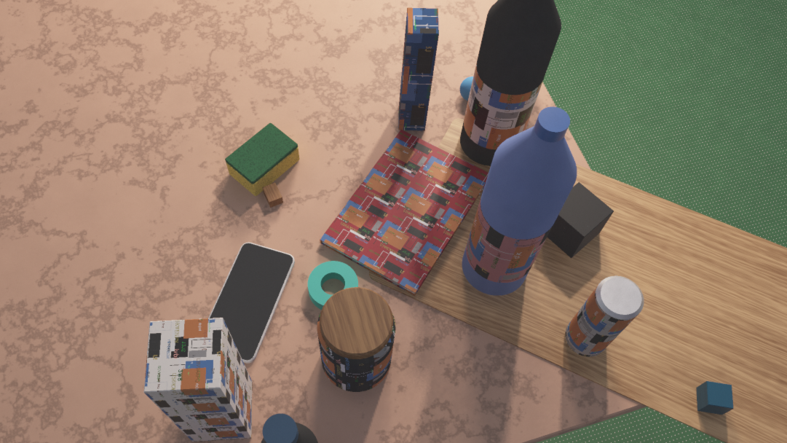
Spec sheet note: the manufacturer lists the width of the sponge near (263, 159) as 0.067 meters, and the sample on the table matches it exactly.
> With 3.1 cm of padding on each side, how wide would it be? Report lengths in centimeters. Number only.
12.9
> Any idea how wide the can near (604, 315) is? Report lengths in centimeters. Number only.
5.3
